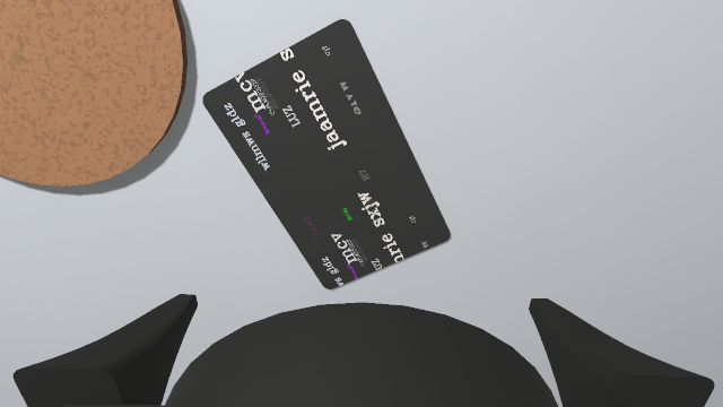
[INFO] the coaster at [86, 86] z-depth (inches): 5
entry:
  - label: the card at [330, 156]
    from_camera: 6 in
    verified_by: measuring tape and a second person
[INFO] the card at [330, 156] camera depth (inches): 6
